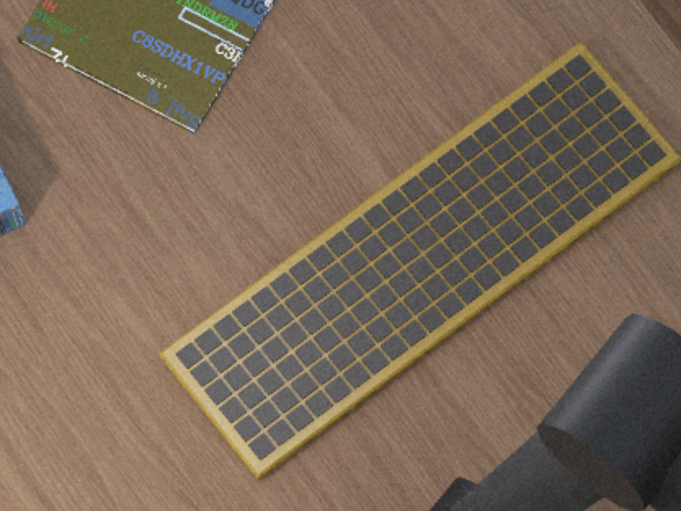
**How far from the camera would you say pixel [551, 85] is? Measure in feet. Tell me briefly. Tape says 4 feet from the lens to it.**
The camera is 4 feet from pixel [551, 85].

